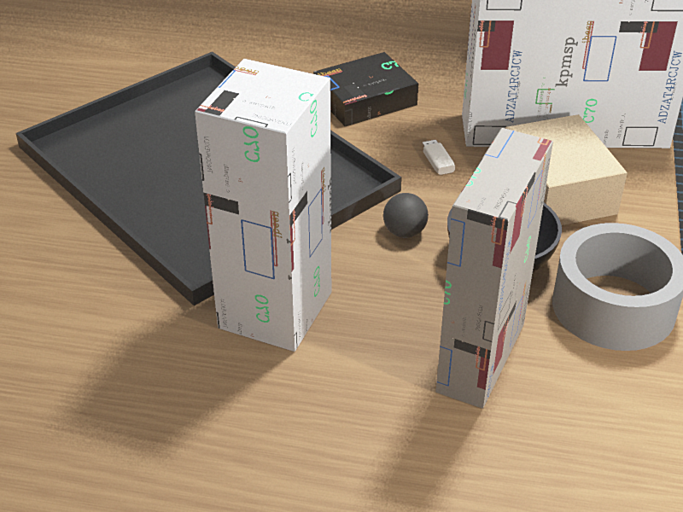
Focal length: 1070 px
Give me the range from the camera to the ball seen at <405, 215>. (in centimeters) ~92.1 centimeters
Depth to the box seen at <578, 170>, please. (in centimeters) ~94.3 centimeters
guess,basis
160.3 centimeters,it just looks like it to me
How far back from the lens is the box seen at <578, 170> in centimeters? ~94.3 centimeters
